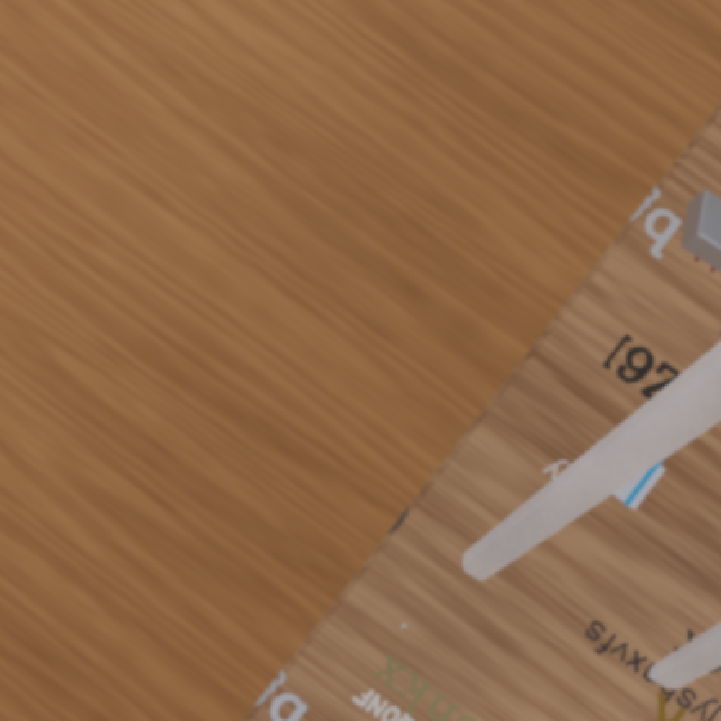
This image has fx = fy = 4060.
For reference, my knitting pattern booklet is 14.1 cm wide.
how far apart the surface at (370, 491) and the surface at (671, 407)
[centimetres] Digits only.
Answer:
95.8
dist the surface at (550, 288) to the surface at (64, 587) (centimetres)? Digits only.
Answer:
24.7
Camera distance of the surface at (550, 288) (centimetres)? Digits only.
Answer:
176.9
